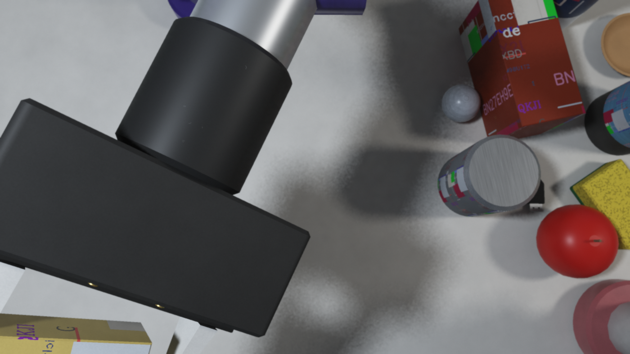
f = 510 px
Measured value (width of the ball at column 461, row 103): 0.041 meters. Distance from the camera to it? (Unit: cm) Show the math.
Actual size = 4.1 cm (from the question)
Endpoints: (447, 90), (474, 116)
Size in pixels = sqrt((474 - 447)^2 + (116 - 90)^2) = 37 px
Depth = focal length * actual size / size in pixels = 510 * 4.1 / 37 = 56.5 cm
